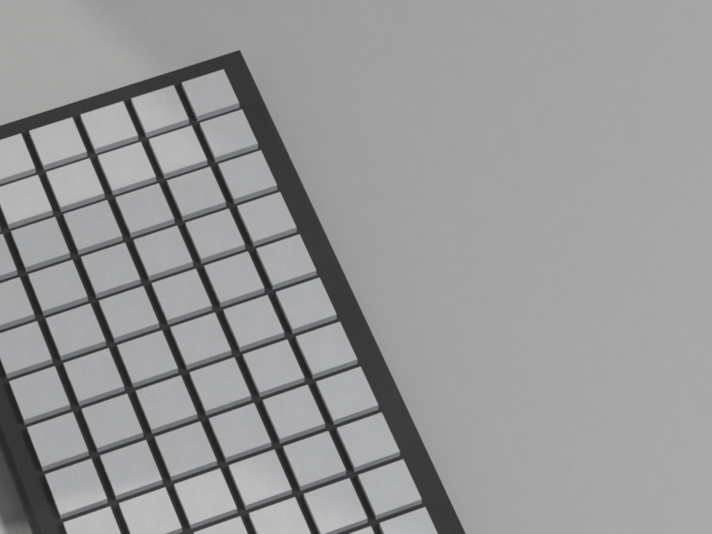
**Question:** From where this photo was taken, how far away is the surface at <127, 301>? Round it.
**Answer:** The camera is 98 cm from the surface at <127, 301>.

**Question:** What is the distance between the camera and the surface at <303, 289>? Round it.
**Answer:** Somewhere near 99 cm.

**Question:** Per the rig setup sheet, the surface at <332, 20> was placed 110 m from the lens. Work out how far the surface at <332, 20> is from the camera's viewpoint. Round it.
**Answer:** Roughly 107 cm. The 110 m figure must have the wrong number or unit.

